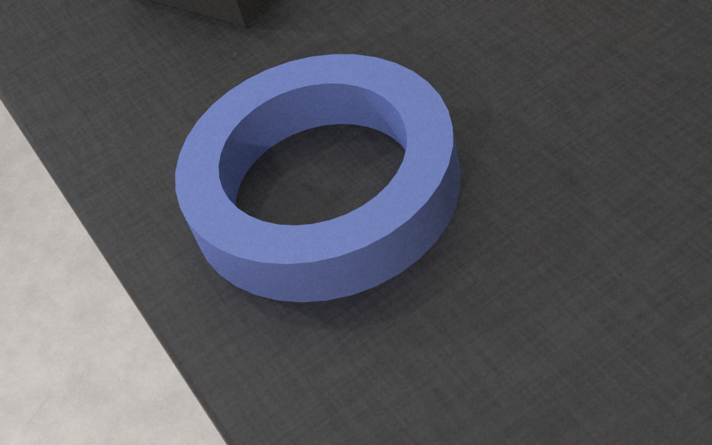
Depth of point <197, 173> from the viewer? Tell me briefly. Approximately 419 mm.
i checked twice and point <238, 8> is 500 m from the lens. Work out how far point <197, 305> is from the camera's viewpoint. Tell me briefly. Around 407 mm.
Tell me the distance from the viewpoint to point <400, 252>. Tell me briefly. Looks like 391 mm.
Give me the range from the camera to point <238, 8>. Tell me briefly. I think there's been a mix-up: it looks like 503 mm, not 500 m.
